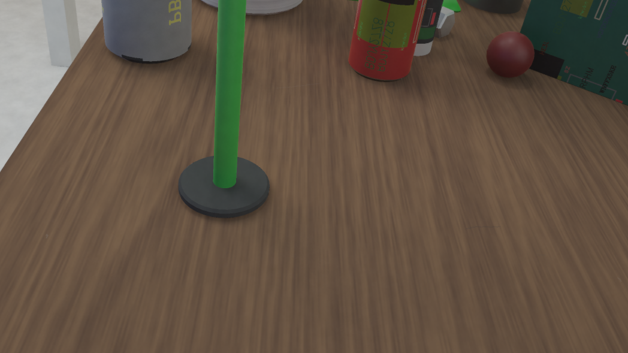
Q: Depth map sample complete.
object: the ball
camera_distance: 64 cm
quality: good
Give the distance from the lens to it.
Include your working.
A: Depth = 64.0 cm (given)
Answer: 64.0 cm
